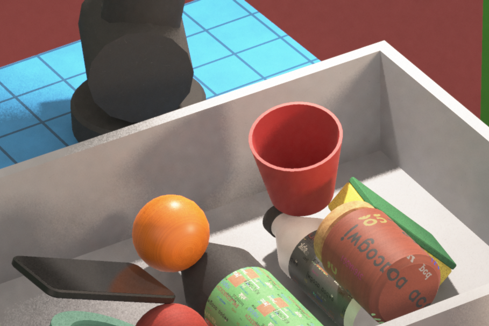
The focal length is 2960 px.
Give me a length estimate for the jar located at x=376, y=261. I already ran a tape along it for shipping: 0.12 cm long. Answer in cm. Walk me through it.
0.12 cm can't be right, so I'll go by the picture.
Depth: about 261.1 cm
Endpoints: (328, 214), (422, 308)
Span in the image = sqrt((422 - 328)^2 + (308 - 214)^2) = 133 px
Actual span = depth * span in the image / focal length = 261.1 * 133 / 2960 = 11.7 cm
